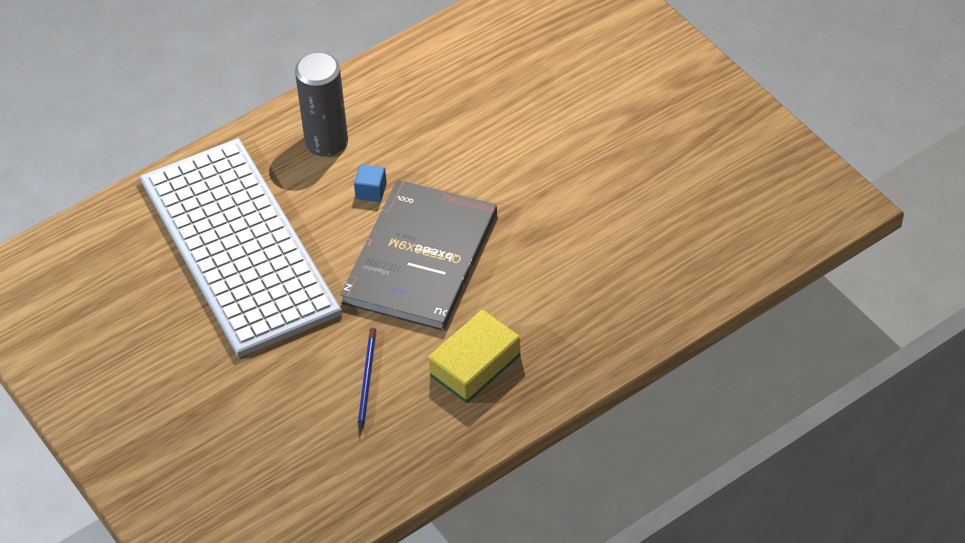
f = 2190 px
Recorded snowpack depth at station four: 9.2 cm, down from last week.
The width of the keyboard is 13 cm.
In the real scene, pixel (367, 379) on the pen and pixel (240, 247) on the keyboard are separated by 24 cm, point to point.
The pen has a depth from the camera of 245 cm.
